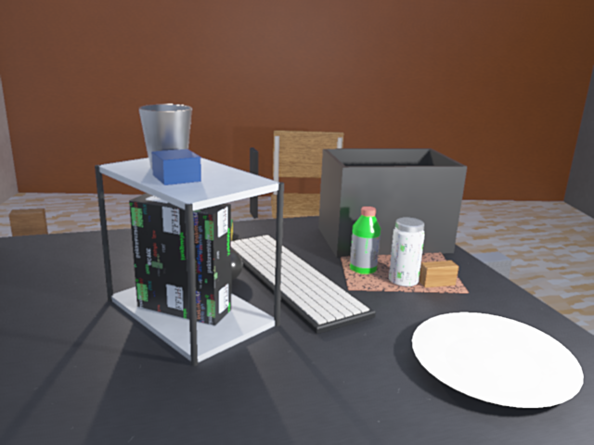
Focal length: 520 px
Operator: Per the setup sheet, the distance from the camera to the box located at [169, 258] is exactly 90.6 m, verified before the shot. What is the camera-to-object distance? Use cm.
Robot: About 90.6 centimetres, going by the photo. Is 90.6 m a typo?
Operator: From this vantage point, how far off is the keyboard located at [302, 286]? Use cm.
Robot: 106.1 centimetres.
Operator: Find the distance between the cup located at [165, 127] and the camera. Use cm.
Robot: 86.6 centimetres.
